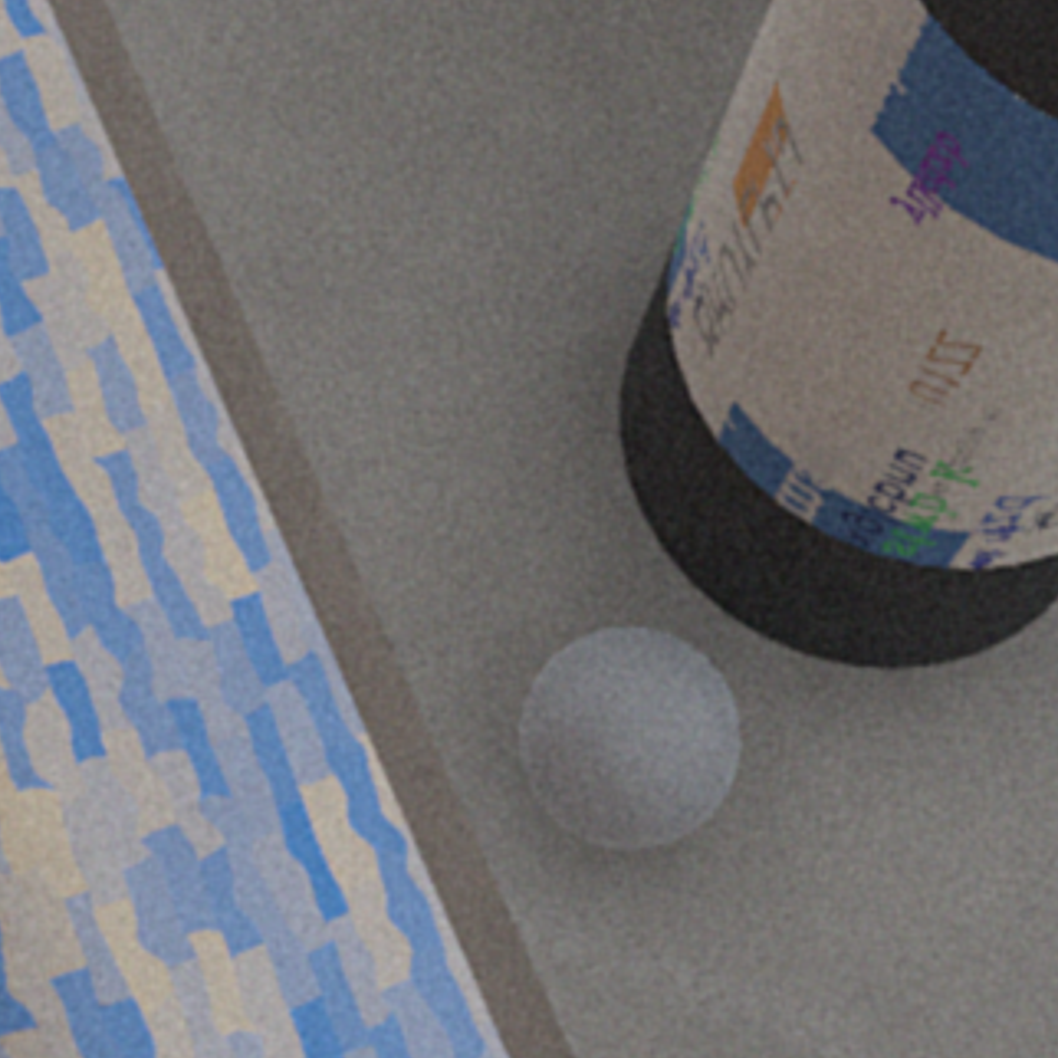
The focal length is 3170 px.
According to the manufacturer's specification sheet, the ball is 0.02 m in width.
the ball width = 0.02 m
